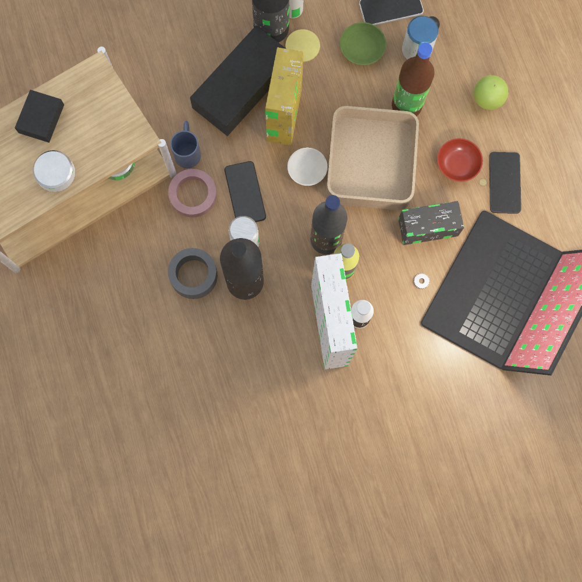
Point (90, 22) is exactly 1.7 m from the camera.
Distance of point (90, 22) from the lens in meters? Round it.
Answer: 1.7 m
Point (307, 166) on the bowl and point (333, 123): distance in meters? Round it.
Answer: roughly 0.1 m
